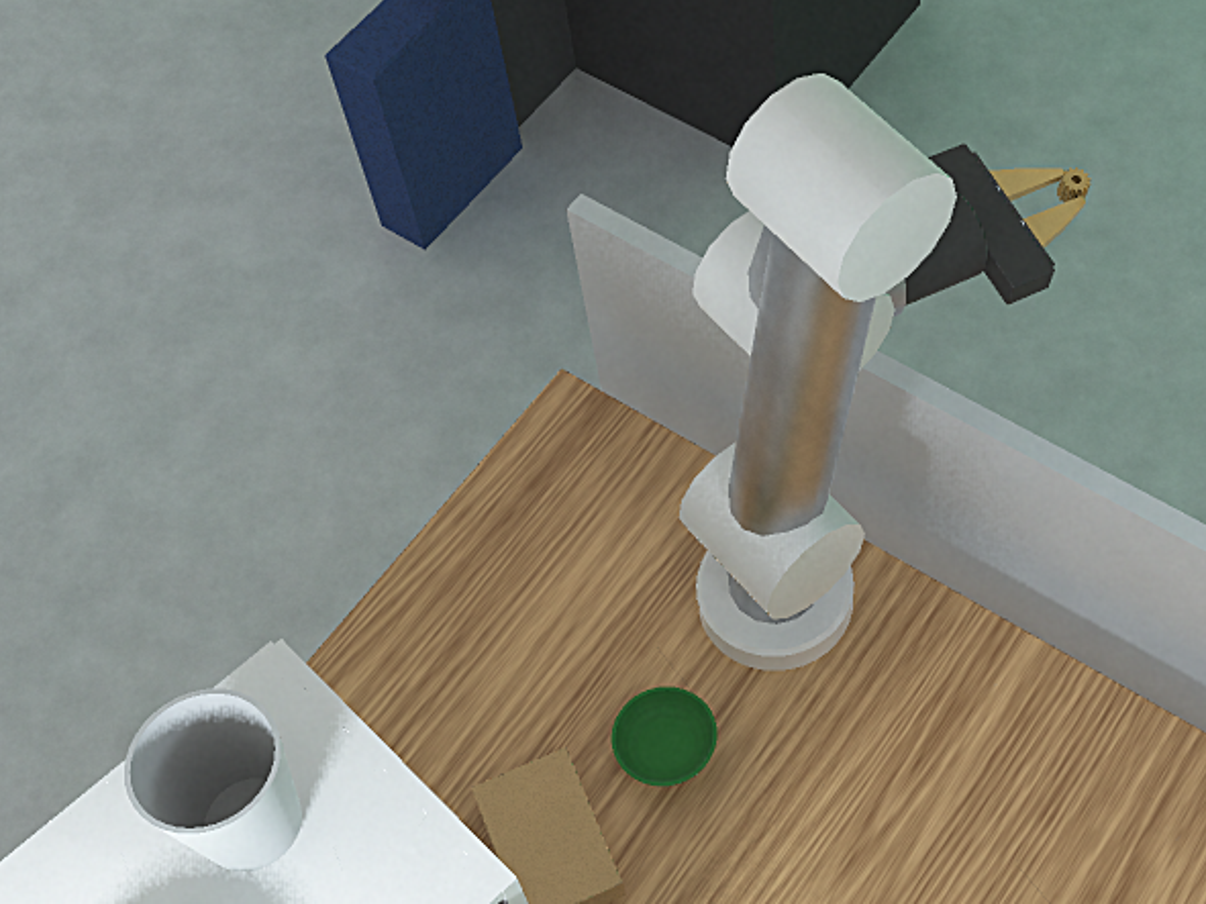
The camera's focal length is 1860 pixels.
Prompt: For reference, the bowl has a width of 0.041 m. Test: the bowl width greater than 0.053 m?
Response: no

